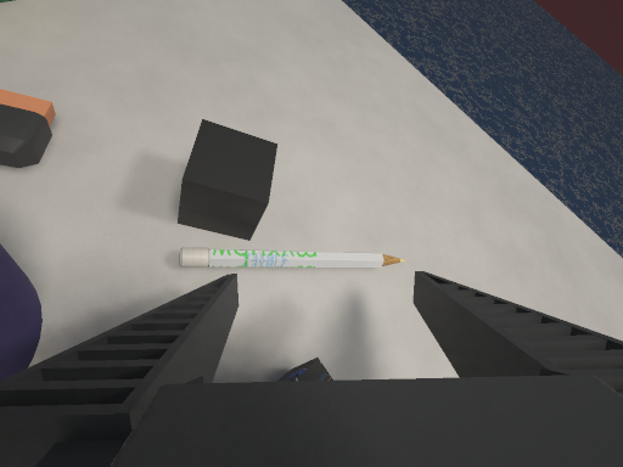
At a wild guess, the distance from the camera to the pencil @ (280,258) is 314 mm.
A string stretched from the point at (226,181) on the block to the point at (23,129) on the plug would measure 97 mm.
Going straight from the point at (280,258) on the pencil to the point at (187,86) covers 141 mm.
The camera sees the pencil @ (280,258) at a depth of 186 mm.
